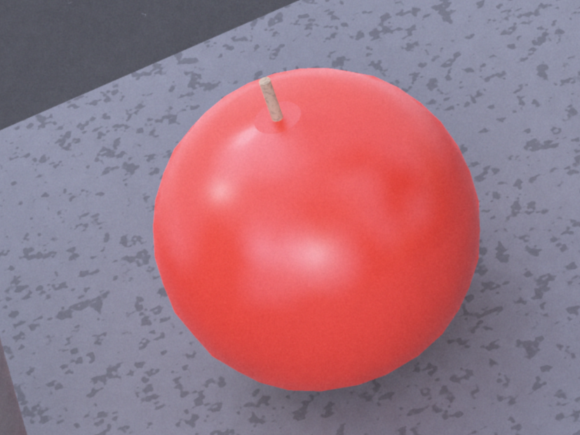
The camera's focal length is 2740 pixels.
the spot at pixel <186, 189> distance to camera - 22.5 inches.
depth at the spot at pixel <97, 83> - 89.8 inches.
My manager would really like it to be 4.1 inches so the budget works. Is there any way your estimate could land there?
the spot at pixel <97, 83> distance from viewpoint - 89.8 inches.
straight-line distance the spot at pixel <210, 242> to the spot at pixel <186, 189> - 0.6 inches.
